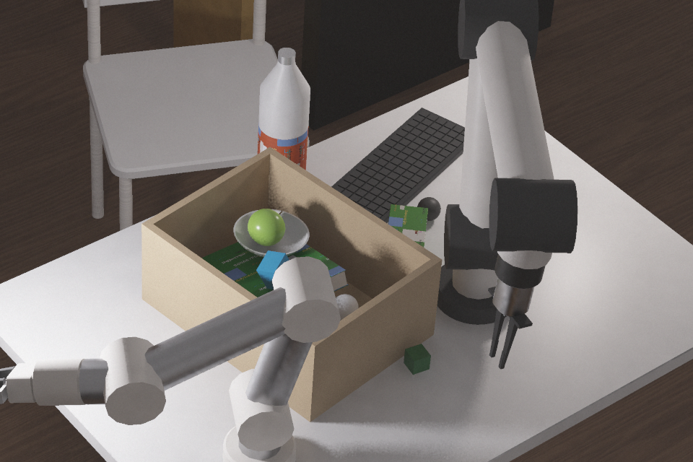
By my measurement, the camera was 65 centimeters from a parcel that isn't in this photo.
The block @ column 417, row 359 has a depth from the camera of 373 centimeters.
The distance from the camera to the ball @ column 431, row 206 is 401 centimeters.
